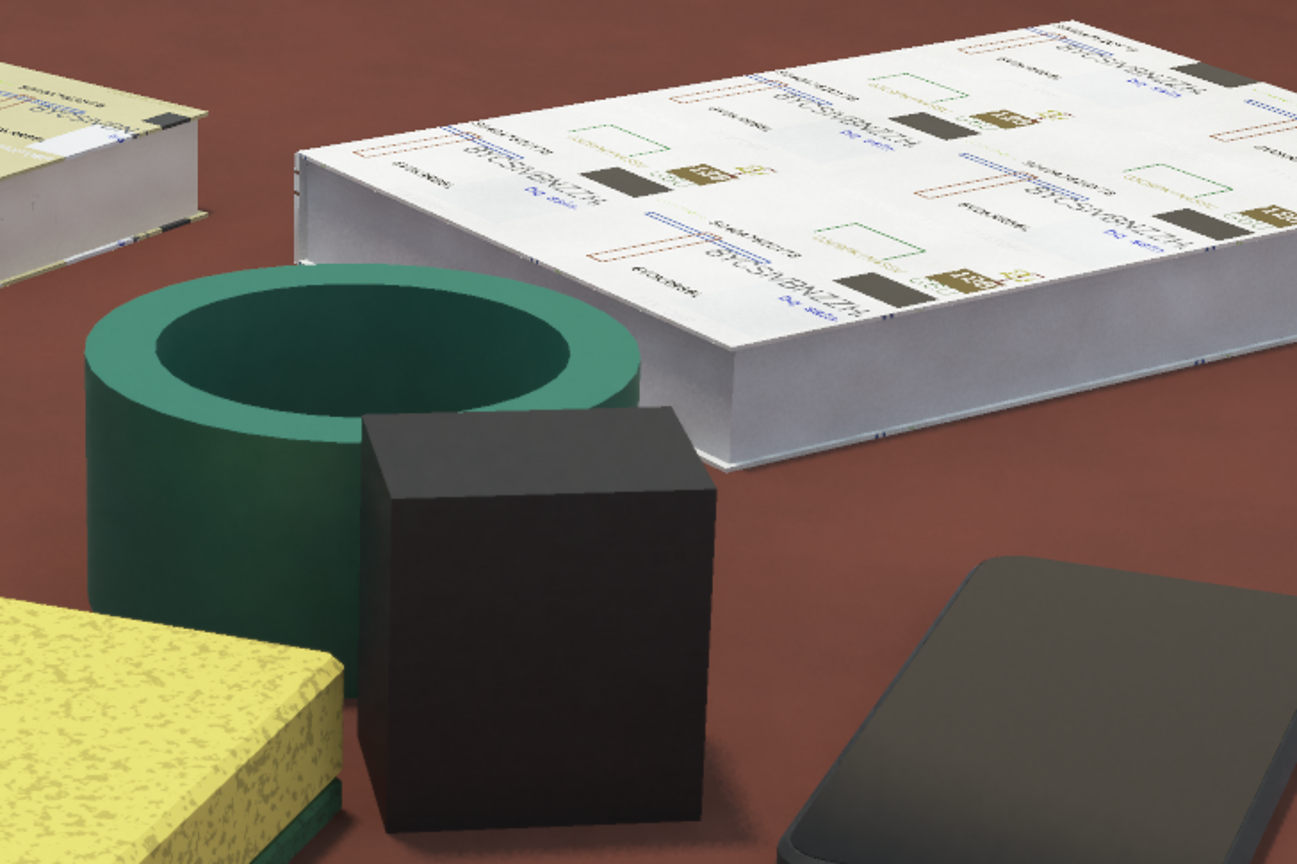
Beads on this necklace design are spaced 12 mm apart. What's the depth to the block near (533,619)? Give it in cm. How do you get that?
Physical size ≈ 6.1 cm
Endpoints: (358, 619), (709, 619)
Size in the image = 709 - 358 = 351 px
Focal length ≈ 4310 px
Distance = focal length * physical size / size in the image = 4310 * 6.1 / 351 = 74.9 cm
